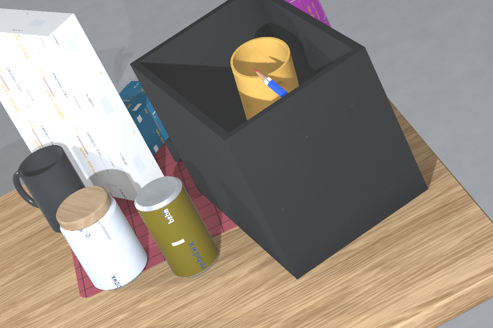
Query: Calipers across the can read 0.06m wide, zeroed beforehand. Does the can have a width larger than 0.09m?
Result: Nope.
